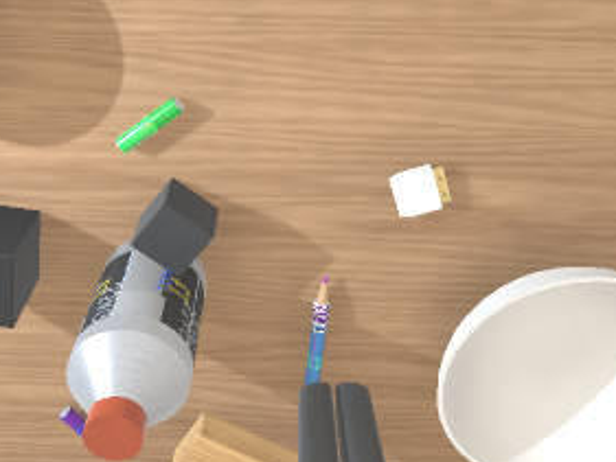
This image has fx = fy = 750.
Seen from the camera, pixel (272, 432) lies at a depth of 21.9 inches.
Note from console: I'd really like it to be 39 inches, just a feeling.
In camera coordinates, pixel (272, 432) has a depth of 21.9 inches.
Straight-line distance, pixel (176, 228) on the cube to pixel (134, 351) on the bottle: 3.1 inches.
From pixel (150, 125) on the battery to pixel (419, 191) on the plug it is 6.4 inches.
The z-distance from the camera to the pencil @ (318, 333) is 19.7 inches.
